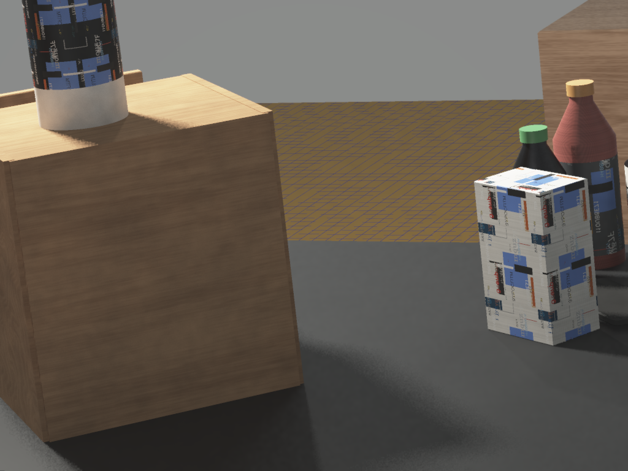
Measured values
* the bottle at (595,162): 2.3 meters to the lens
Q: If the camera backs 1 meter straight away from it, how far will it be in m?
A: 3.3 meters.
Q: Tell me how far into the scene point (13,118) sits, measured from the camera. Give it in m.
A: 2.13 meters.
